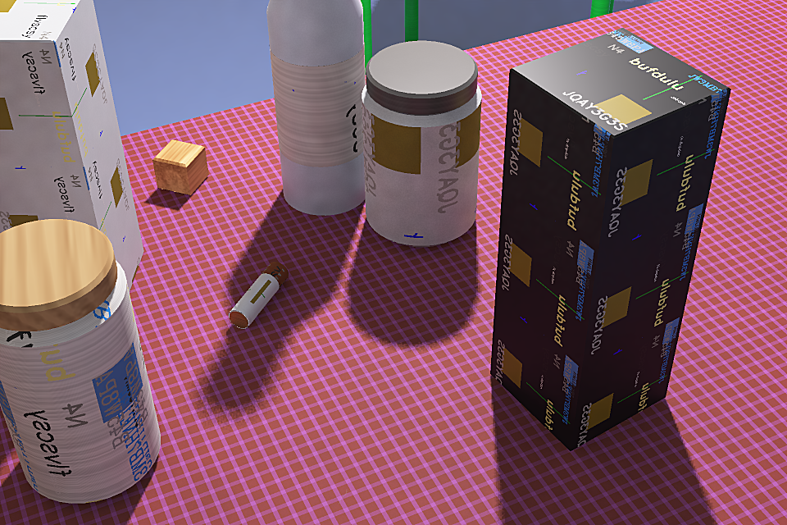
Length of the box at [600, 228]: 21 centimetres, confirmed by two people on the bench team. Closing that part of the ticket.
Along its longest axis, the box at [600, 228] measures 21 centimetres.
